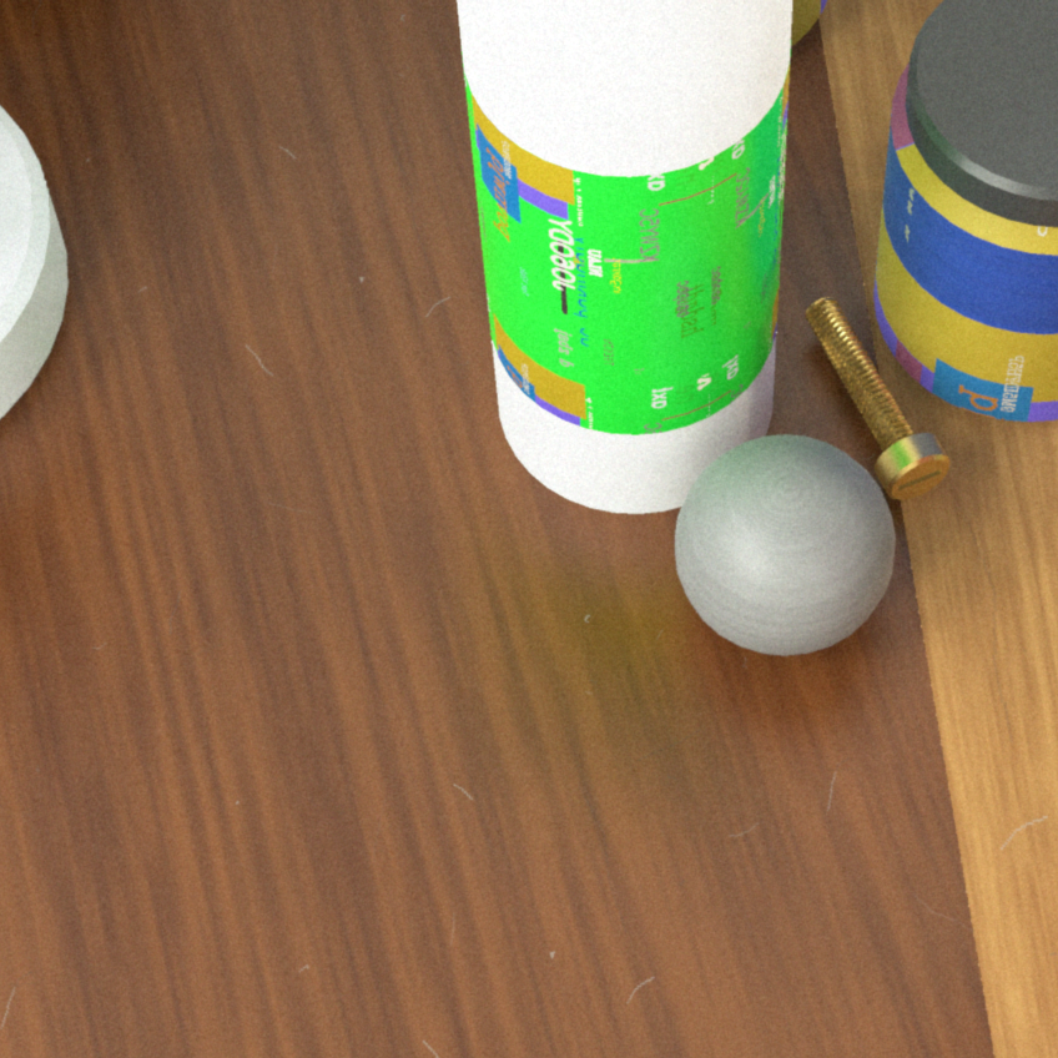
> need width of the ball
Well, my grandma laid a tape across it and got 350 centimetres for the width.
I think there's been a mix-up: it looks like 5.6 centimetres, not 350 centimetres.
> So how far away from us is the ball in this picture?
72.7 centimetres
